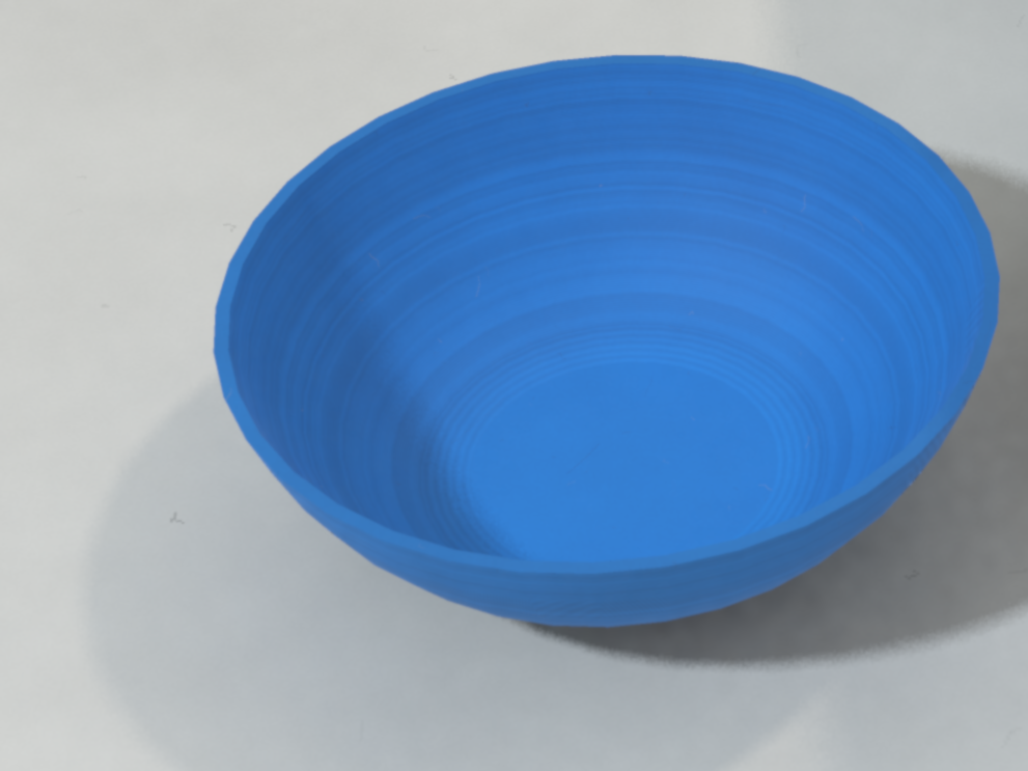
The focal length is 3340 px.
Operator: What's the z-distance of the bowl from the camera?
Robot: 72.7 cm
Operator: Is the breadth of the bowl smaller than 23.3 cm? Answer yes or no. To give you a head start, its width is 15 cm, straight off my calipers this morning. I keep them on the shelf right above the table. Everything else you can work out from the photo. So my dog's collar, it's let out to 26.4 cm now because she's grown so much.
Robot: yes
